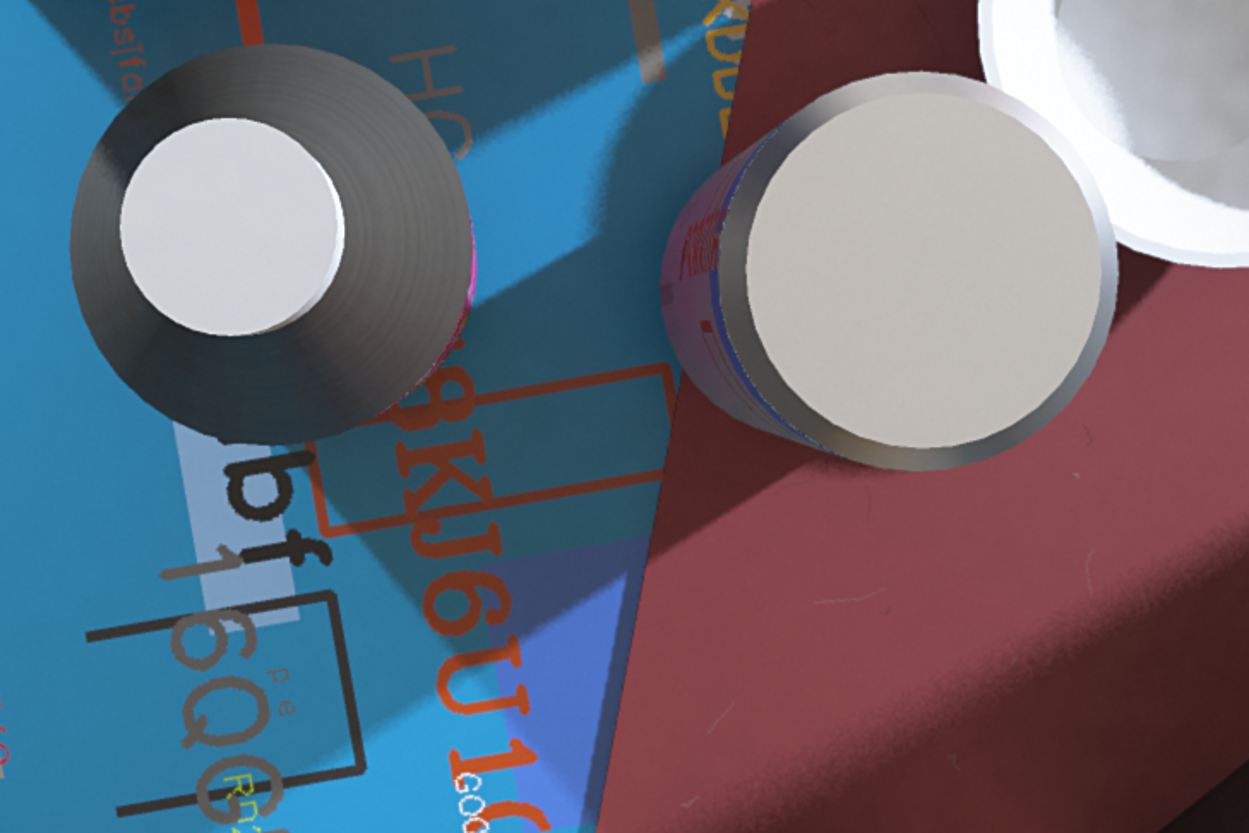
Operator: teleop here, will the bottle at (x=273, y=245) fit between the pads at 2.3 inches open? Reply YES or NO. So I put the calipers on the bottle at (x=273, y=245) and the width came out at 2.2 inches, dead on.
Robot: YES
